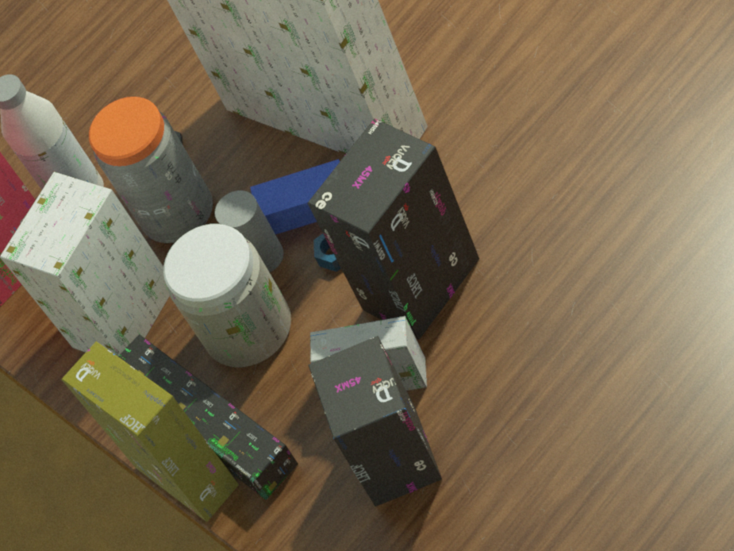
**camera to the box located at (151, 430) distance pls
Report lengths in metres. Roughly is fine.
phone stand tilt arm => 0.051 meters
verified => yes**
About 1.4 meters.

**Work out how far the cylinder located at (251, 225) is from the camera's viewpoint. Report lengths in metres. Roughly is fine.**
About 1.6 meters.

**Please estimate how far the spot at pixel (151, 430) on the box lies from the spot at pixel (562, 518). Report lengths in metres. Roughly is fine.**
About 0.3 meters.

